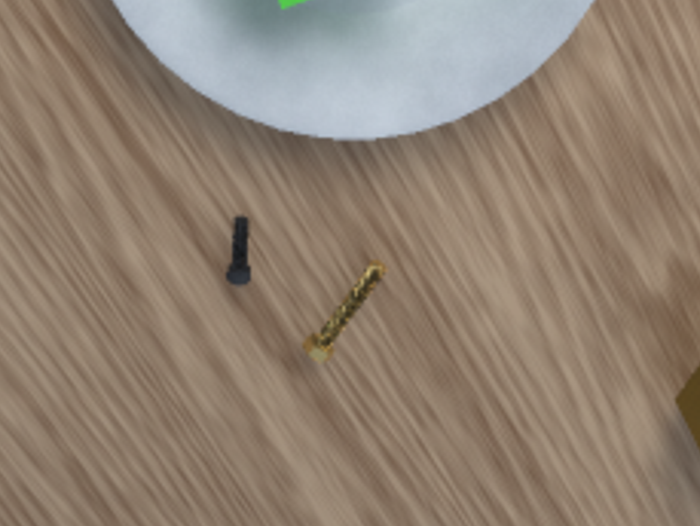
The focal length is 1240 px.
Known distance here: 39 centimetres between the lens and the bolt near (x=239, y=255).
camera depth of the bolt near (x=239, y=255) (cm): 39
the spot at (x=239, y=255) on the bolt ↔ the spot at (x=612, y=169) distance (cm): 12.1
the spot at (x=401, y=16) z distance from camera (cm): 35.8
